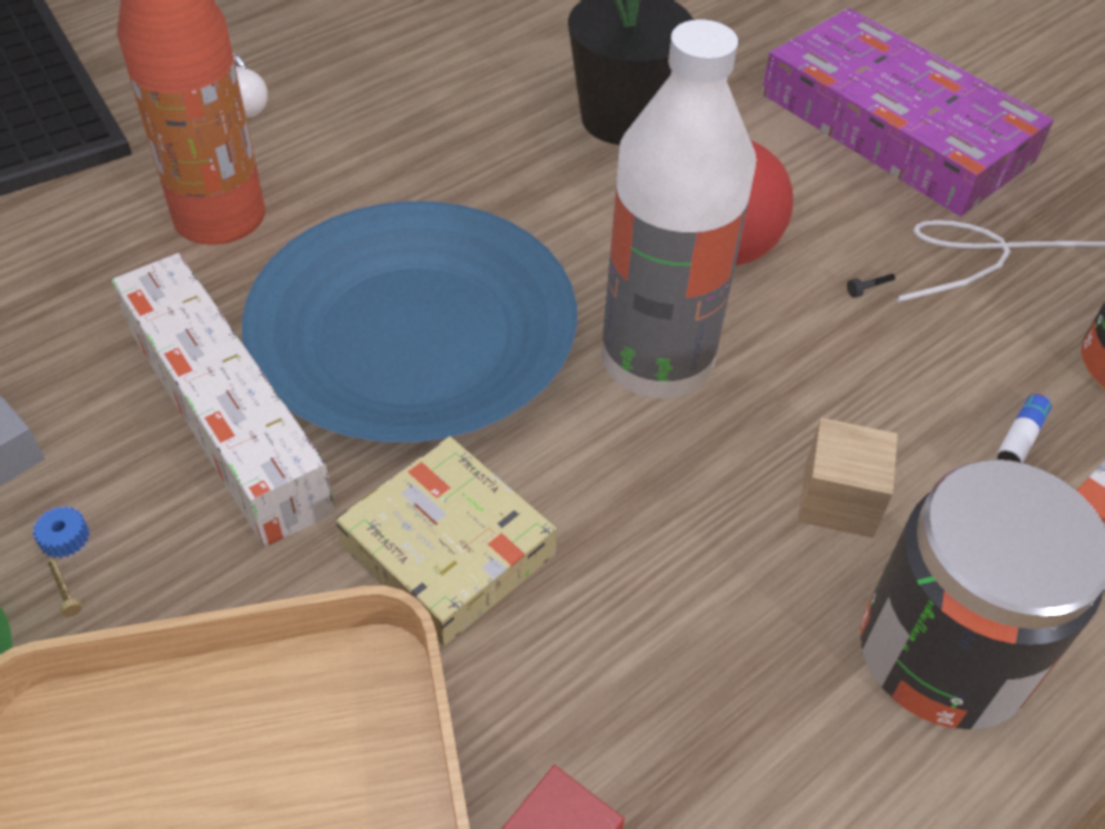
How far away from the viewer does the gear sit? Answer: Close to 591 millimetres.
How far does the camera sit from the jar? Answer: 470 millimetres, roughly.
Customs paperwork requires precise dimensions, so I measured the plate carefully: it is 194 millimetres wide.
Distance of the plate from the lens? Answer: Depth: 702 millimetres.
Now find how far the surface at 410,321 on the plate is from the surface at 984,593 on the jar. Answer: Straight line: 371 millimetres.
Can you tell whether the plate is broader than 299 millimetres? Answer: No.
